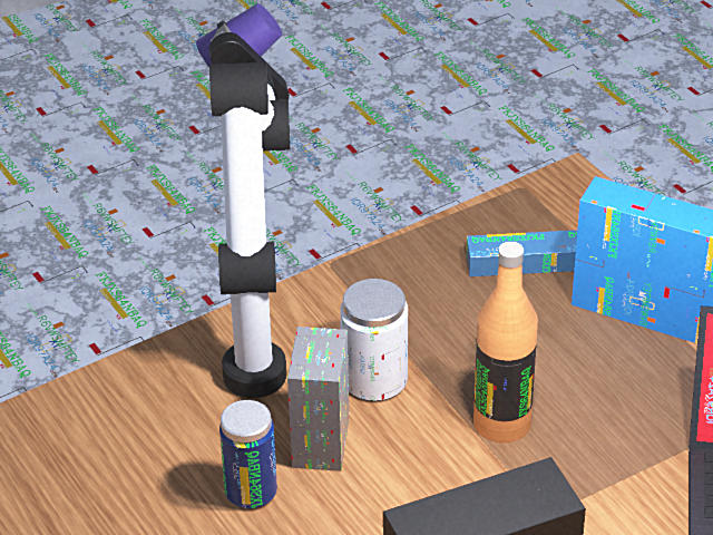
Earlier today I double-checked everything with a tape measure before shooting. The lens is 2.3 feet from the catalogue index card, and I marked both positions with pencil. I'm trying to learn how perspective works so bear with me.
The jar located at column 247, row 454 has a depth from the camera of 7.8 feet.
